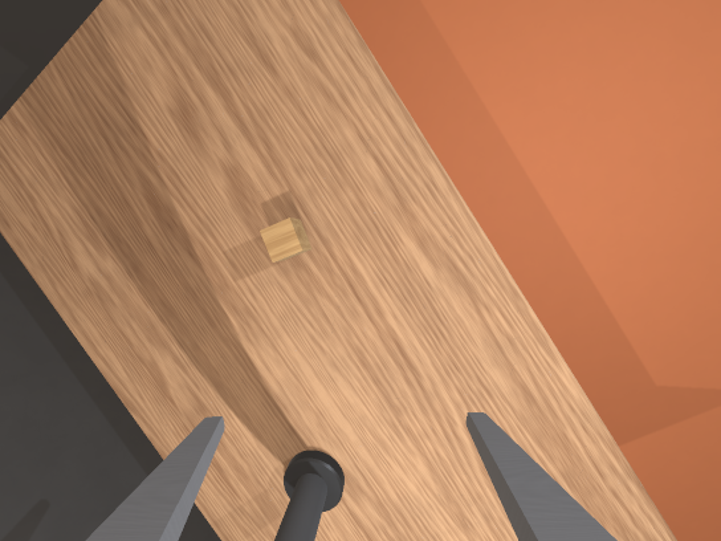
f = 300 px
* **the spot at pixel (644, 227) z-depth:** 40.9 inches
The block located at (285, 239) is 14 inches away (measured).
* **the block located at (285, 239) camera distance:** 14 inches
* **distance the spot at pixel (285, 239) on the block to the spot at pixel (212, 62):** 9.6 inches
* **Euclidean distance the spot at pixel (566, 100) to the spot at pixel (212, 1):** 41.4 inches
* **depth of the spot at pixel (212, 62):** 15.1 inches
